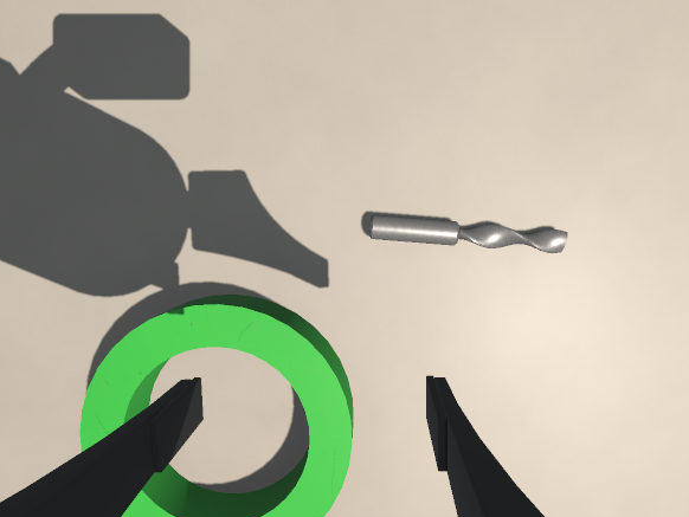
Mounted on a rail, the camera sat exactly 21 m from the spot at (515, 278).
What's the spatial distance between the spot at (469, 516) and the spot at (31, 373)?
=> approximately 22 cm
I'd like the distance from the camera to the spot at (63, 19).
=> approximately 21.3 cm
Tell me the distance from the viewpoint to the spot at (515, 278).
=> Roughly 21.4 cm. The 21 m figure must have the wrong number or unit.
